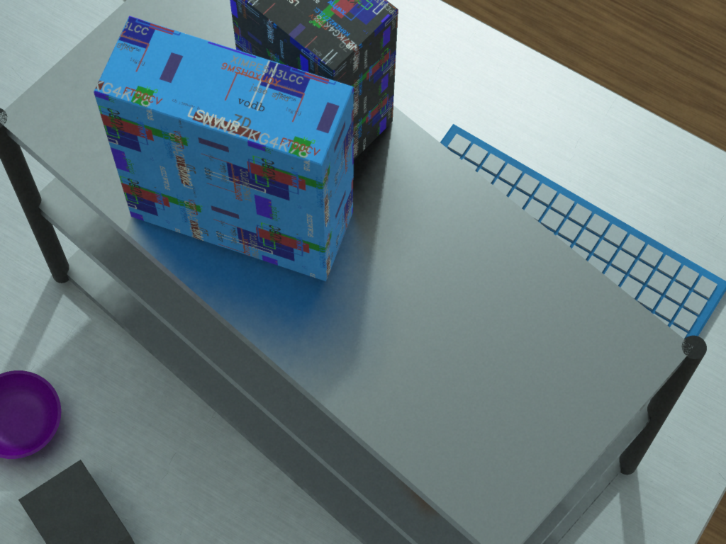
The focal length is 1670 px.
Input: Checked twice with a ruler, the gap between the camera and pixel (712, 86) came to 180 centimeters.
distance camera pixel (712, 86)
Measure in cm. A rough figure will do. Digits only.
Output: 180
